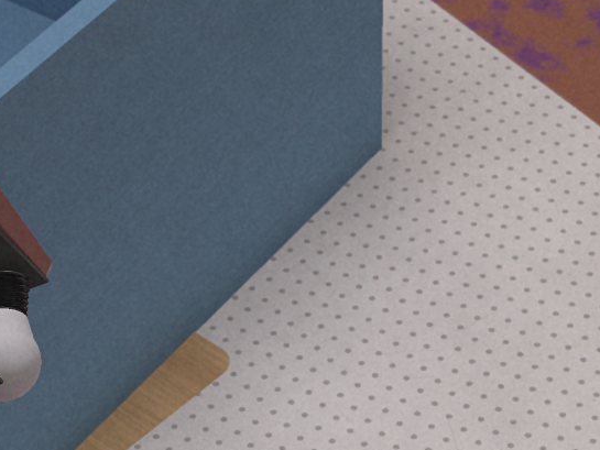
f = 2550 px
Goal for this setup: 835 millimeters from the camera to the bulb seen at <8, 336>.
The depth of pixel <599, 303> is 1210 millimeters.
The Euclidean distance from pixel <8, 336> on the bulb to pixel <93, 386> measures 447 millimeters.
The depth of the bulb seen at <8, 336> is 690 millimeters.
